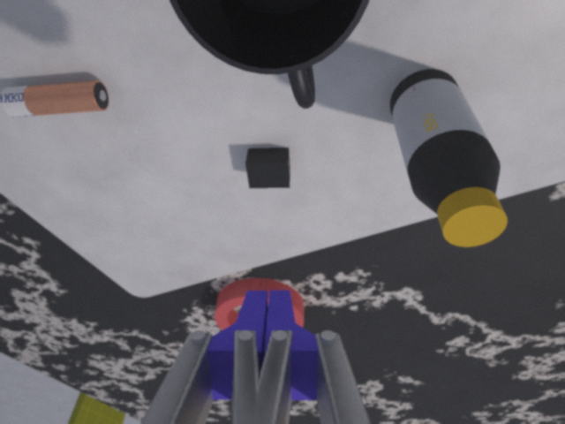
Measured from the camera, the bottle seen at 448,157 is 210 mm away.
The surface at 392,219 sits 375 mm from the camera.
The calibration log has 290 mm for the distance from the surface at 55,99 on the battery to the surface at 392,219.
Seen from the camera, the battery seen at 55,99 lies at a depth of 279 mm.
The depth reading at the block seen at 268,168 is 312 mm.
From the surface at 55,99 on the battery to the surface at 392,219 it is 290 mm.
